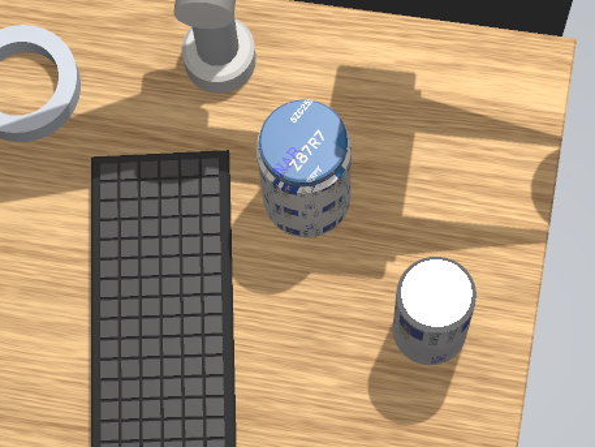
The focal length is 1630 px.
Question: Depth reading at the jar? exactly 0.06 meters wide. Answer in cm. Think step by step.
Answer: Real size ≈ 6.0 cm (your figure)
Opposite edges: (258, 168), (350, 168)
Size in the image = 350 - 258 = 92 px
Distance = focal length · real size / size in the image = 1630 · 6.0 / 92 = 106.3 cm
